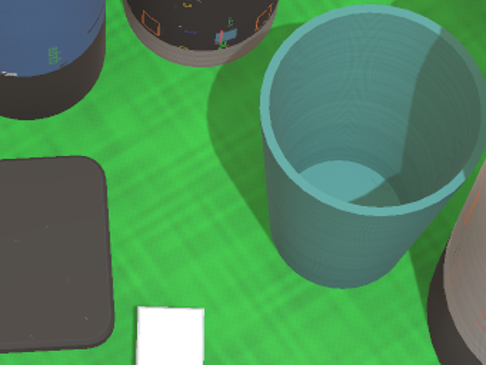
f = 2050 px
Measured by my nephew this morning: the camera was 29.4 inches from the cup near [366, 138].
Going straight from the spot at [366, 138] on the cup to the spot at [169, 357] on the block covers 4.3 inches.
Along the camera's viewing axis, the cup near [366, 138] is 29.4 inches out.
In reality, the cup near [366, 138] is 2.8 inches wide.
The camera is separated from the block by 28.7 inches.
